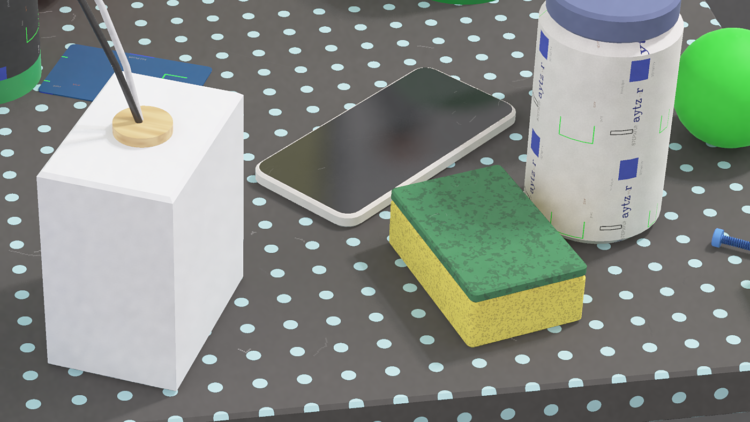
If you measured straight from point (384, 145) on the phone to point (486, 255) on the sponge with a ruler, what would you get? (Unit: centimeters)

Around 14.4 centimeters

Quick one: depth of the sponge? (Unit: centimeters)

Around 112.4 centimeters

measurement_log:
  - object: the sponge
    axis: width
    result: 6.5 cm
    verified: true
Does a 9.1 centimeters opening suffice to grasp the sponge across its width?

Yes

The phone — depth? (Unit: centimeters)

Around 116.8 centimeters

